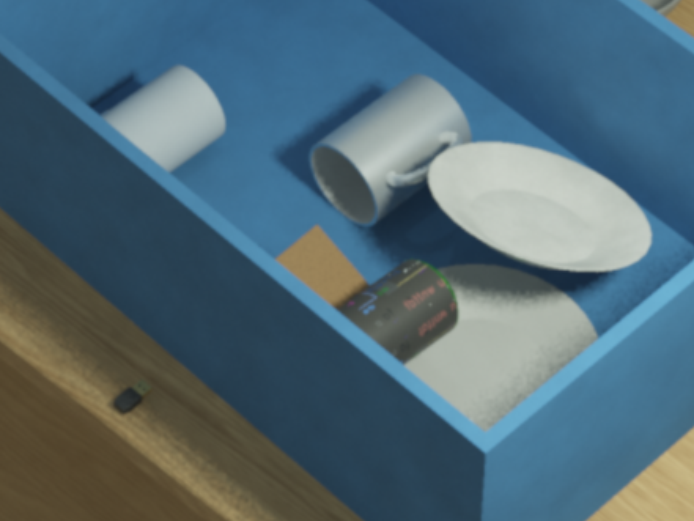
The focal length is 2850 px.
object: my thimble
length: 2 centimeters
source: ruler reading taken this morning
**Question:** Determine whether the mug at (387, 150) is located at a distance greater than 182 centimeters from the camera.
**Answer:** Yes.

